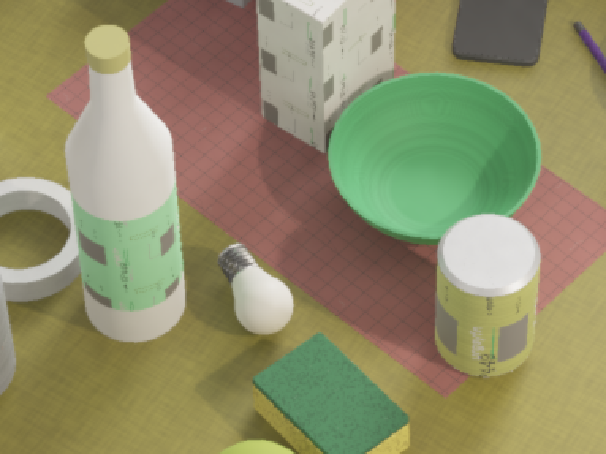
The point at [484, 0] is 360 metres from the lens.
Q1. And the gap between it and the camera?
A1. About 2.37 metres, going by the photo. Is 360 metres a typo?

